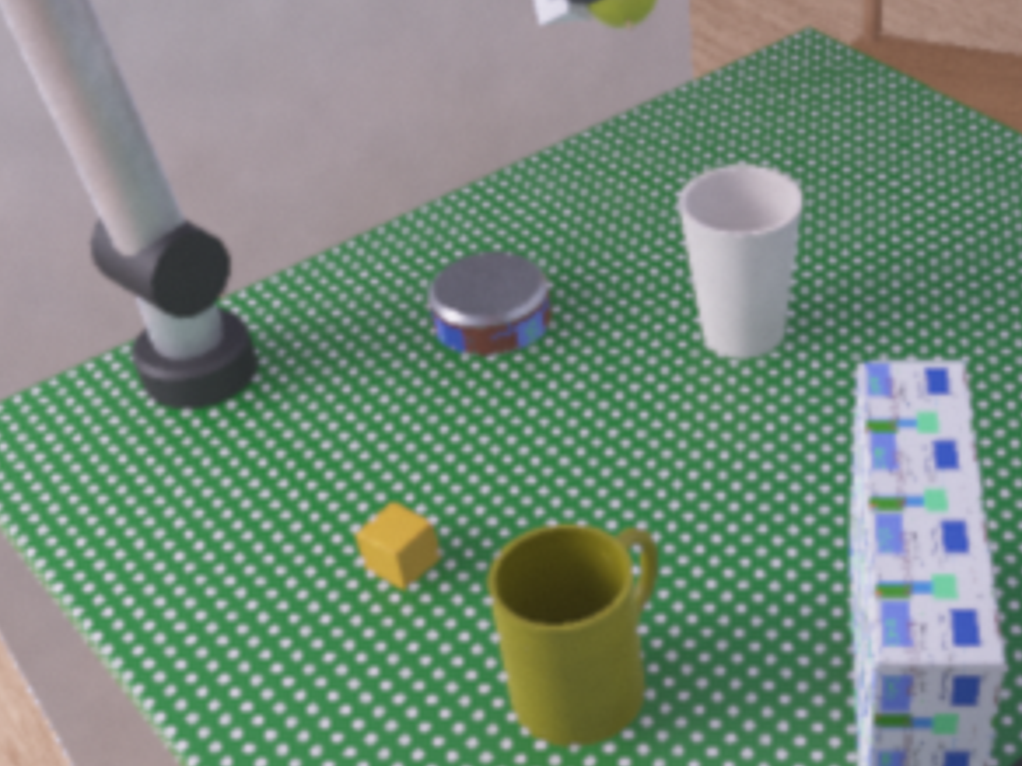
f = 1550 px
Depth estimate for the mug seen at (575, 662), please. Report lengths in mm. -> The depth is 802 mm.
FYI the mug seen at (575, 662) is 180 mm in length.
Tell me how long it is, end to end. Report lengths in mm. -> The stated value is 180 mm.
